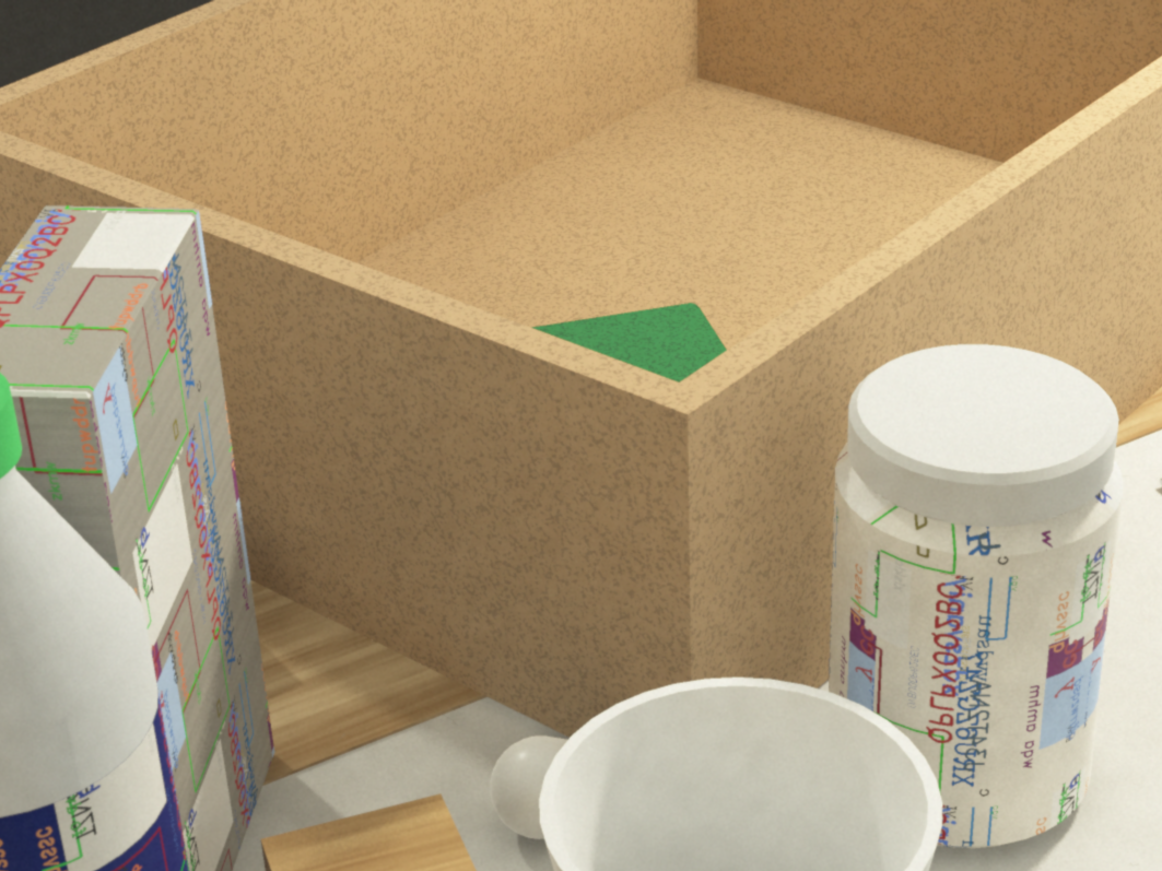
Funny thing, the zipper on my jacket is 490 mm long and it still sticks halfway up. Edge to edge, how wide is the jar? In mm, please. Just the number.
68
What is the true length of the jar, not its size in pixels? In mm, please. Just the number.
128
